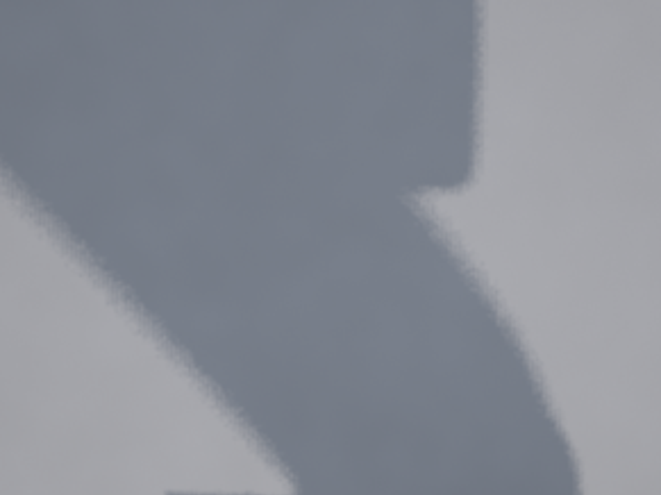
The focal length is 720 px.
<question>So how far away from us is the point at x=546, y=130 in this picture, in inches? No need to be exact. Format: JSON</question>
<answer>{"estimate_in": 7}</answer>
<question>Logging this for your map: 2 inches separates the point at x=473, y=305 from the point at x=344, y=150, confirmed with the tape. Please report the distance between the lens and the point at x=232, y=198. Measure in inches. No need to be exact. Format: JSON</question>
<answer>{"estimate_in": 7}</answer>
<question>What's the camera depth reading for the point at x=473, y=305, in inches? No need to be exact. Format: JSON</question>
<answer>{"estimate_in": 7}</answer>
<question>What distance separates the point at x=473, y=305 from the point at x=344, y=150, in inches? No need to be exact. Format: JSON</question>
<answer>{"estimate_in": 2}</answer>
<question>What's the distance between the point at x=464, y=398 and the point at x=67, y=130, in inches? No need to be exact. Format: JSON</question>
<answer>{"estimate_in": 5}</answer>
